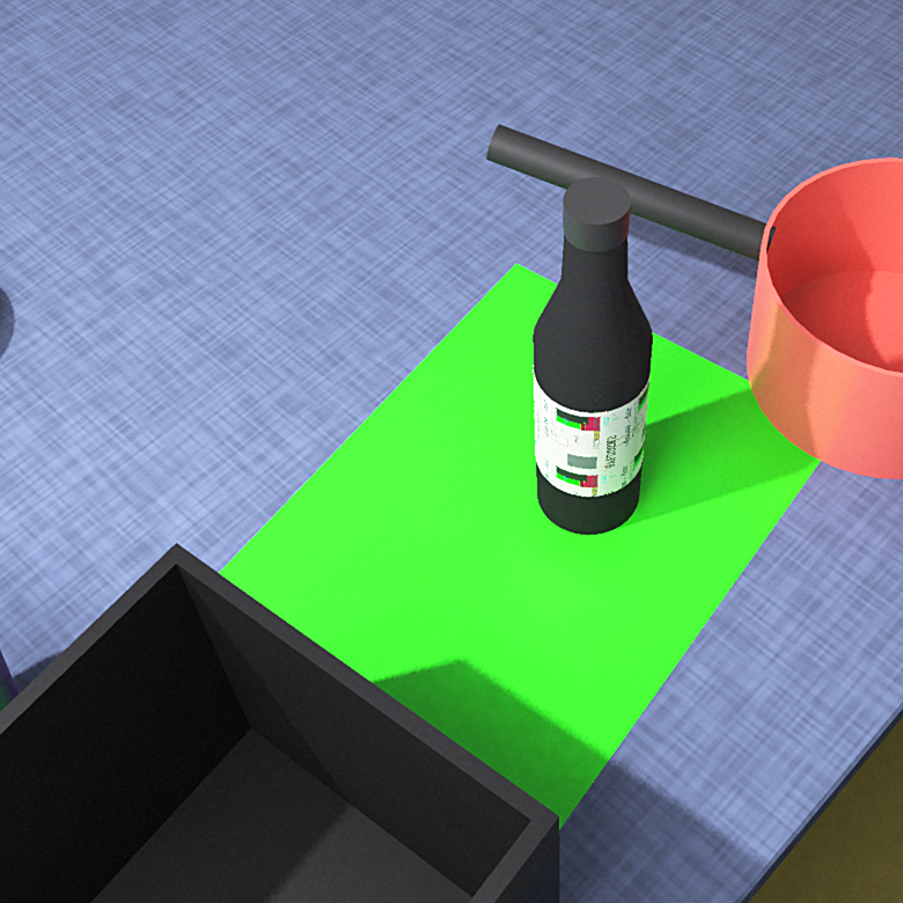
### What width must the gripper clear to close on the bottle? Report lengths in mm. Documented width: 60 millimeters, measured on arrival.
60 mm

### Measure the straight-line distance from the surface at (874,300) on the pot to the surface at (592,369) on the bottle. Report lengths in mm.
roughly 304 mm

